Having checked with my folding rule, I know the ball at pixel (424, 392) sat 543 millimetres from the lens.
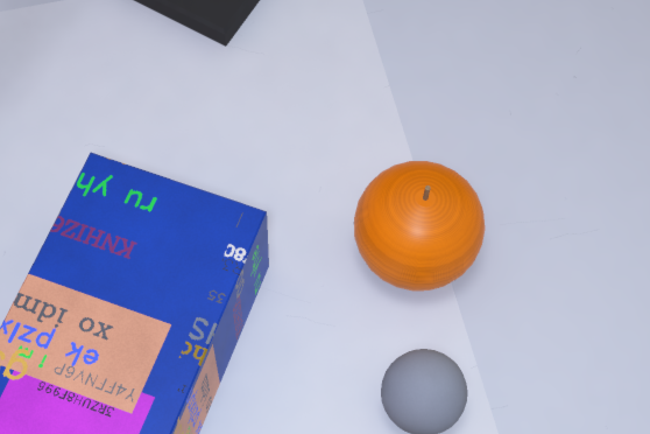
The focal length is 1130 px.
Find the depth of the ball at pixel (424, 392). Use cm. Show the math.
Depth ≈ 54.3 cm, as given
There's nothing to calculate: the depth is 54.3 cm.
